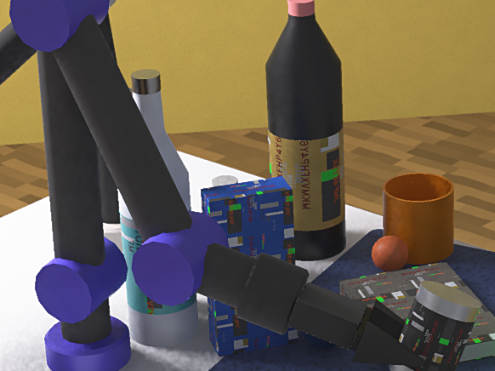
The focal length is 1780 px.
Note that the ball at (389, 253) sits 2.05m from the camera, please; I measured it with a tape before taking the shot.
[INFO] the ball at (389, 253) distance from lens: 2.05m.
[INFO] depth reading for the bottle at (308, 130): 2.04m.
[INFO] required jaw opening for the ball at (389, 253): 0.04m.
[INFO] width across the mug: 0.08m.
